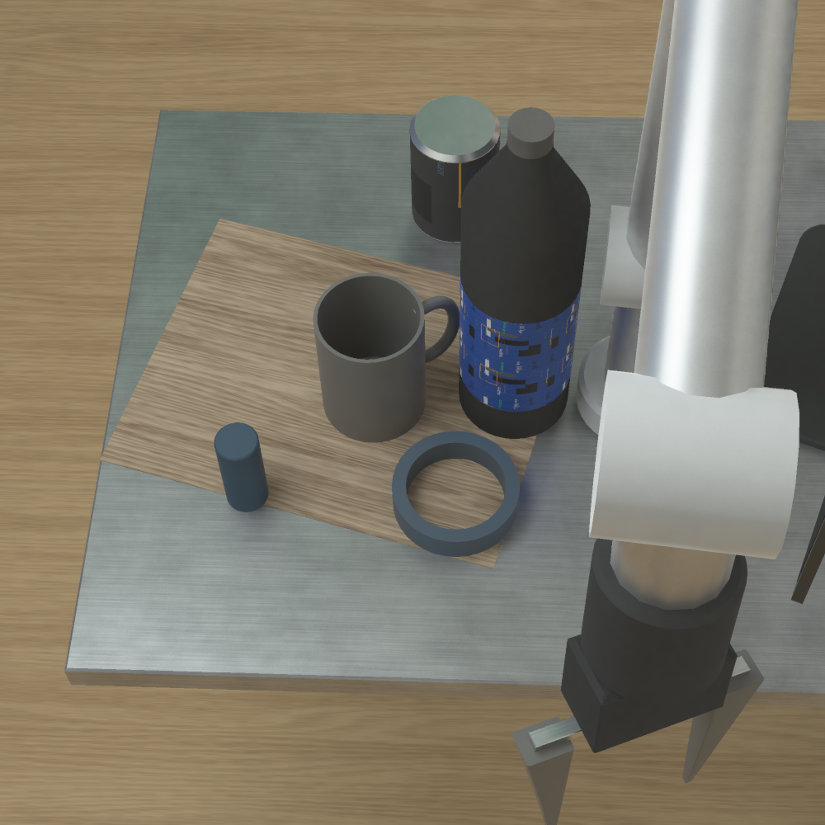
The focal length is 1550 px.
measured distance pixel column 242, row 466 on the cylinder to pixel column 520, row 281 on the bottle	25.1 centimetres.
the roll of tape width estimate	9.6 centimetres.
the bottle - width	8.5 centimetres.
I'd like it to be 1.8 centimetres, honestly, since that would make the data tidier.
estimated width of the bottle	8.5 centimetres.
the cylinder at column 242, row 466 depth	114.1 centimetres.
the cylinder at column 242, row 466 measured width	3.2 centimetres.
